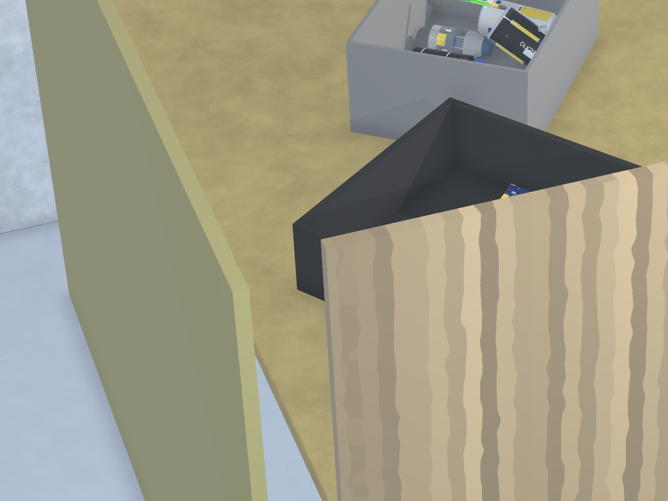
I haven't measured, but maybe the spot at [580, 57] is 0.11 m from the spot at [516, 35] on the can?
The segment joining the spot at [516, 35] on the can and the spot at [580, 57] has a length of 0.13 m.
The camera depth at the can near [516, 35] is 3.75 m.
